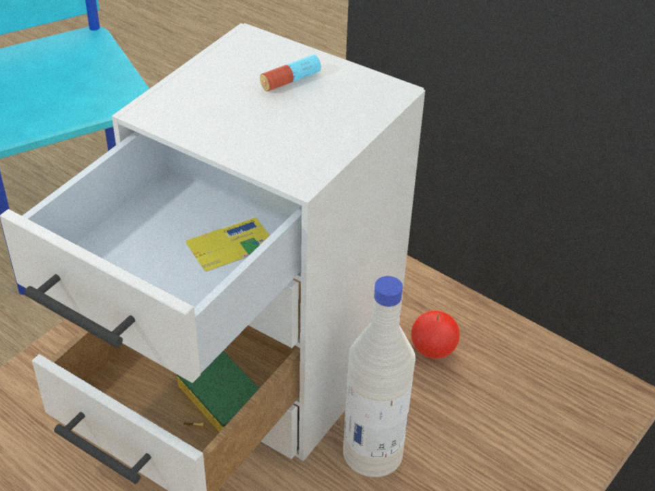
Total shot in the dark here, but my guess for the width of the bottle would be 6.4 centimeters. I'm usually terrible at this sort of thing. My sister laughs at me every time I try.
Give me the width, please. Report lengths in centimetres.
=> 7.4
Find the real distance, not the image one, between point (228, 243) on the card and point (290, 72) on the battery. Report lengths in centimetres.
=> 20.5
